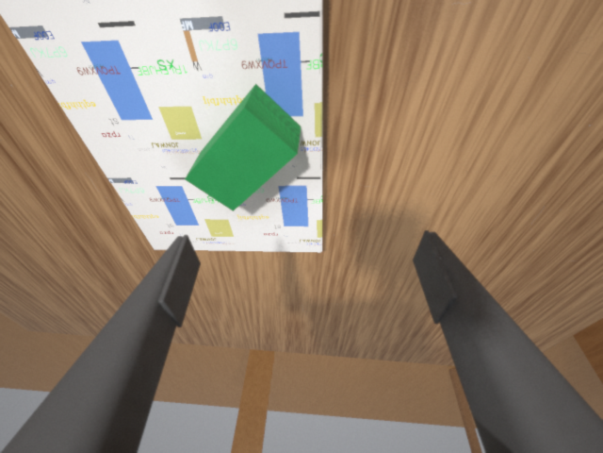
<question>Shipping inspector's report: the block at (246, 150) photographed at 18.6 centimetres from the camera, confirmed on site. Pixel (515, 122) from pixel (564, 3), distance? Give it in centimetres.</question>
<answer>7.7 centimetres.</answer>
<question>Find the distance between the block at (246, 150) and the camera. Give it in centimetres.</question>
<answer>18.6 centimetres.</answer>
